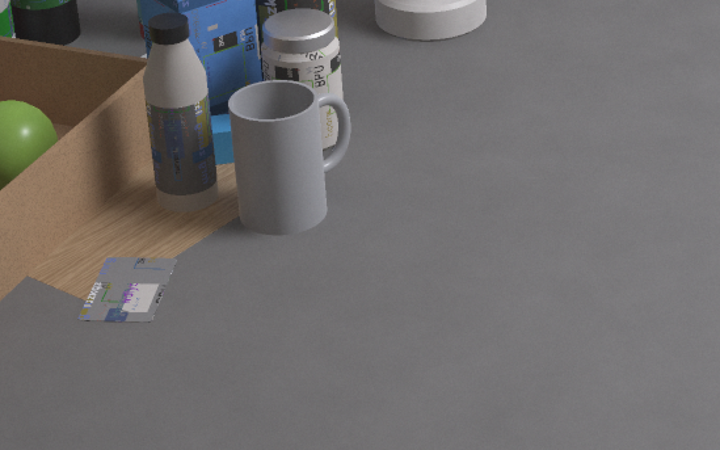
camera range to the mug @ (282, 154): 1.5 metres
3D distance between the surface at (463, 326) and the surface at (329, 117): 0.3 metres
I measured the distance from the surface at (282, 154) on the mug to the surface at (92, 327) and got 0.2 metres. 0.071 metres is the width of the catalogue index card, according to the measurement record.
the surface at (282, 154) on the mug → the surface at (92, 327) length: 0.2 metres
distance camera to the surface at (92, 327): 1.6 metres
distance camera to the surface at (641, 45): 1.9 metres
